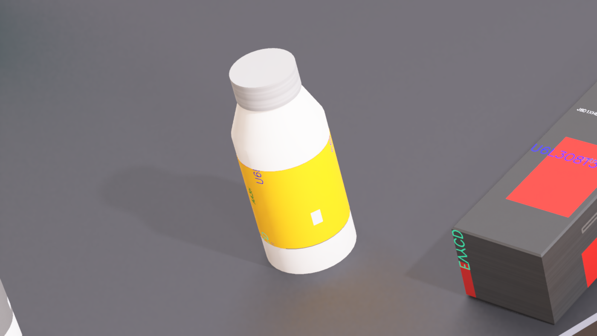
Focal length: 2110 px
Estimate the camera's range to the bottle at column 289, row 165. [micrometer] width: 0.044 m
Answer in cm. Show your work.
True span = 4.4 cm (your figure)
Edges: (242, 173), (333, 147)
Span in pixels = sqrt((333 - 242)^2 + (173 - 147)^2) = 95 px
Distance = focal length * true span / span in pixels = 2110 * 4.4 / 95 = 97.7 cm
